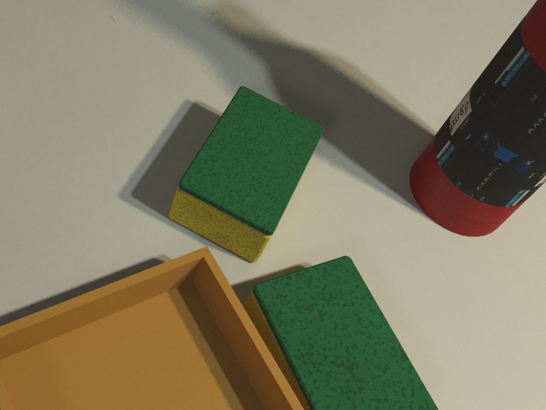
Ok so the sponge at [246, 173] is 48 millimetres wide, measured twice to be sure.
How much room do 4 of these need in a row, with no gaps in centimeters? 19.2 cm
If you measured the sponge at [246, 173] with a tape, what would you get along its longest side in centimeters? around 7.9 cm
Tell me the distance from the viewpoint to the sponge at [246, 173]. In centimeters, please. around 35.1 cm
